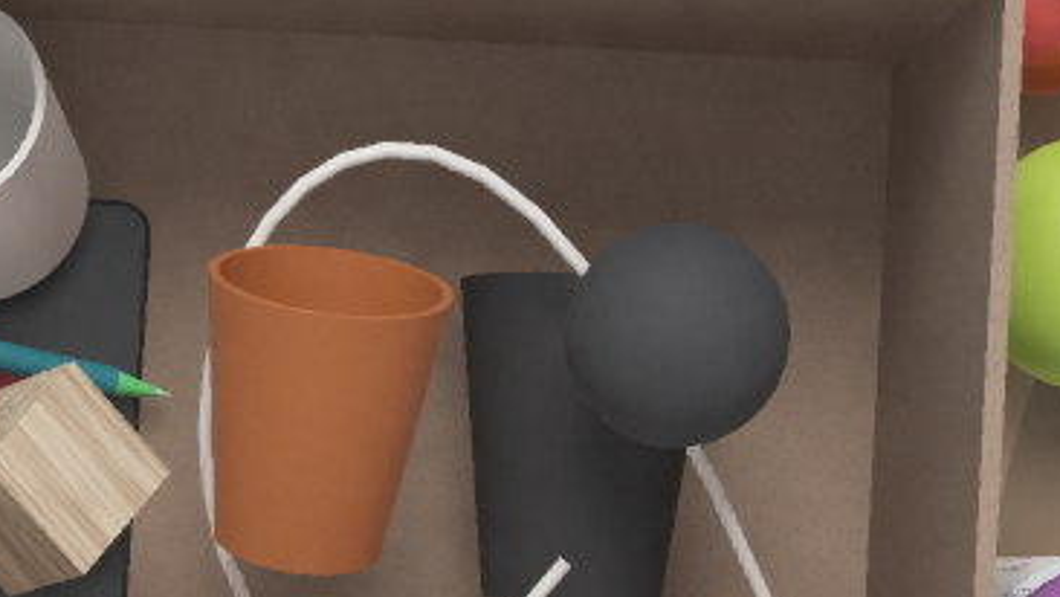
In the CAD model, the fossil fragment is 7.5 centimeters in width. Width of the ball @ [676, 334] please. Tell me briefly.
My estimate is 6.5 centimeters.
